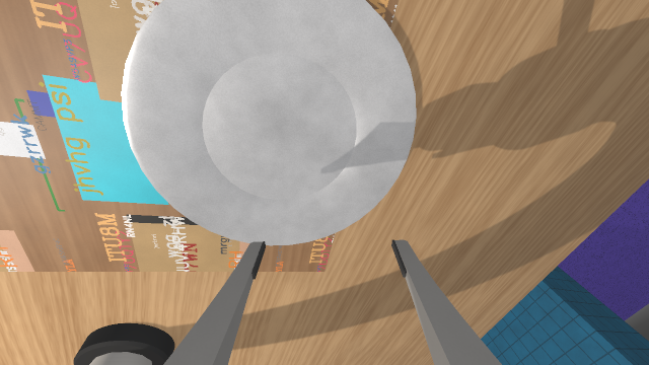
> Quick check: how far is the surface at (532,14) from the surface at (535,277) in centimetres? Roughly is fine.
35 cm
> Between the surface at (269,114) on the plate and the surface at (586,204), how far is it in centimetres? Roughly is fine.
38 cm
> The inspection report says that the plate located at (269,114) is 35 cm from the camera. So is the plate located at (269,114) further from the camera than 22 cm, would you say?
yes
